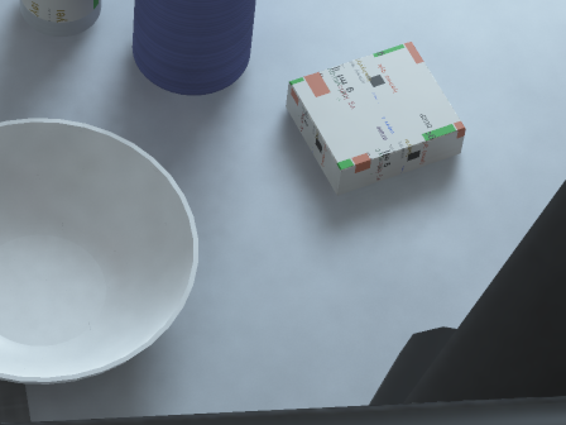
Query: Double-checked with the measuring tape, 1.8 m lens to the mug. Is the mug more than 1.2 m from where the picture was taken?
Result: Yes
